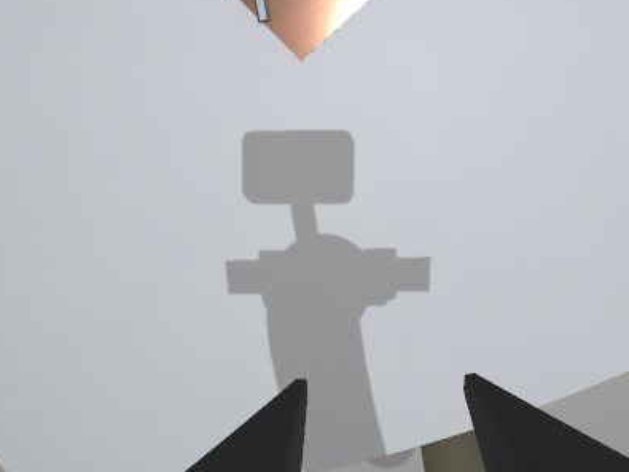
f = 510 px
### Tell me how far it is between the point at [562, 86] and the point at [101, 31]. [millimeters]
327 mm

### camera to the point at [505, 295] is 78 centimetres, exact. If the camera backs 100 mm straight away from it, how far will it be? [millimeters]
880 mm

